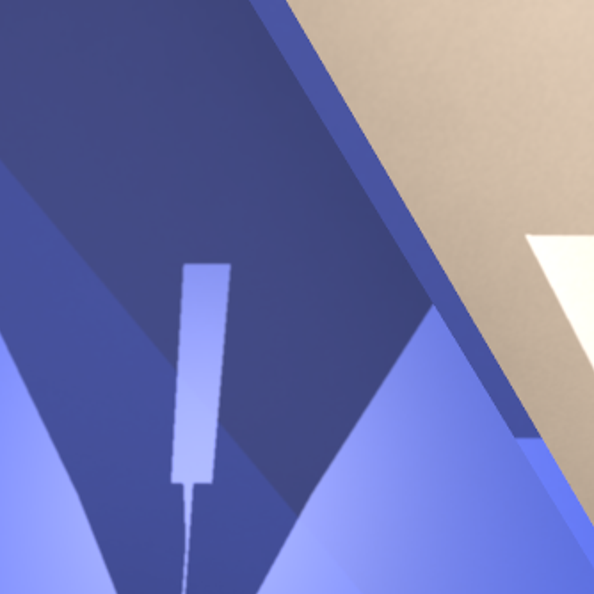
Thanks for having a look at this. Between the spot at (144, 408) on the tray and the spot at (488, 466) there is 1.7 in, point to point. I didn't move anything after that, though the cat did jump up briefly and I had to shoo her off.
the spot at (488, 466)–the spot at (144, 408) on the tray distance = 1.7 in
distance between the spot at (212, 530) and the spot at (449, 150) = 2.2 in
